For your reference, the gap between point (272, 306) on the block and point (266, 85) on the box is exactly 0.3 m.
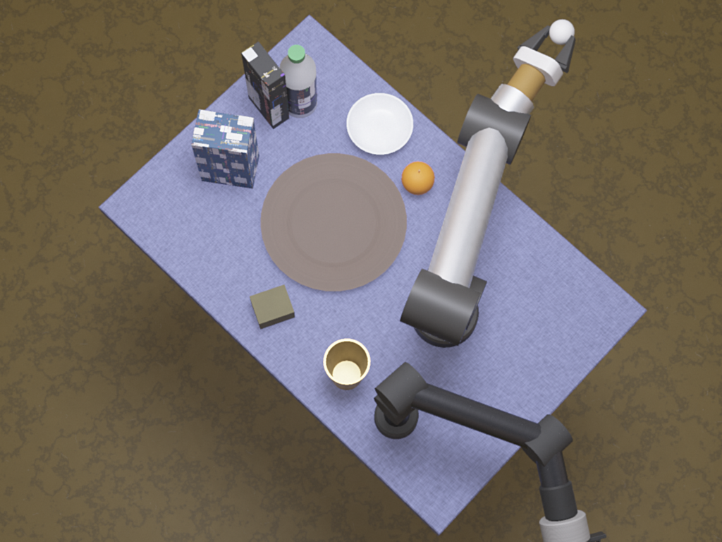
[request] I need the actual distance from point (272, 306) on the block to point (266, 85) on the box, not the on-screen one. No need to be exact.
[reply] 0.3 m
